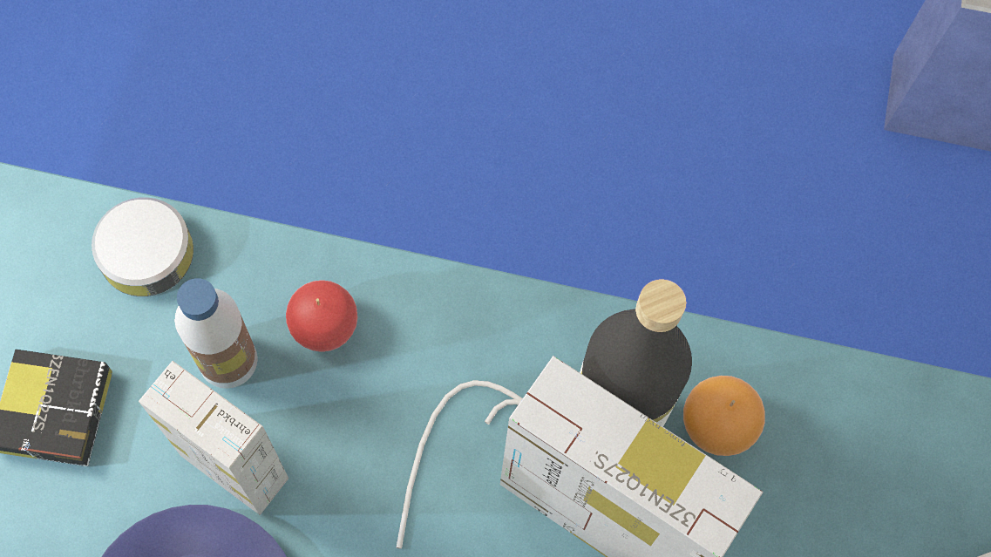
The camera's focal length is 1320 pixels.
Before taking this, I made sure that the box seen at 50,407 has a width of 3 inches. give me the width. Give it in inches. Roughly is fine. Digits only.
3
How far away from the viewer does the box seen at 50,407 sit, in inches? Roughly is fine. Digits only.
39
